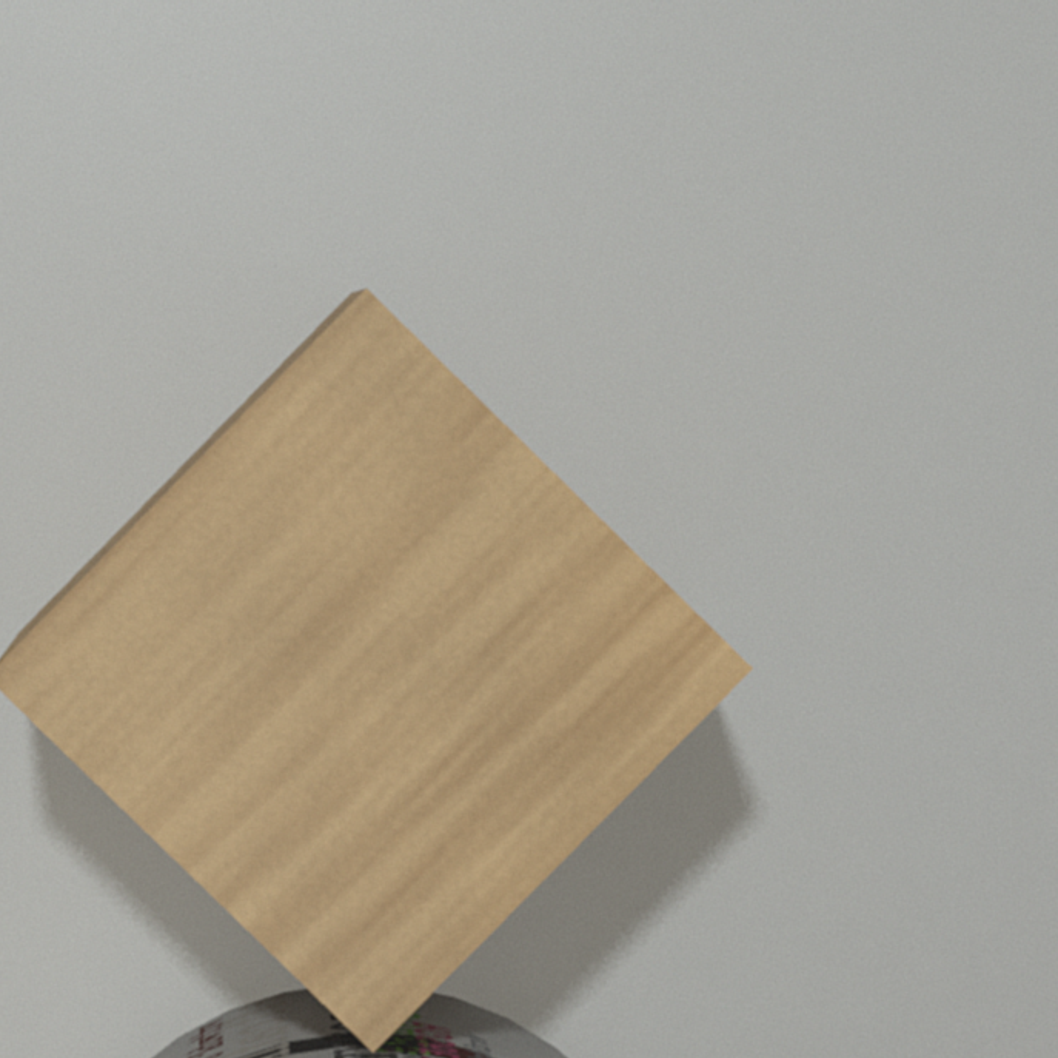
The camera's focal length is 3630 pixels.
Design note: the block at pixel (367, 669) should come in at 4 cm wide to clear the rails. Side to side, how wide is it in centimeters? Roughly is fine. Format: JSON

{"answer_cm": 6}

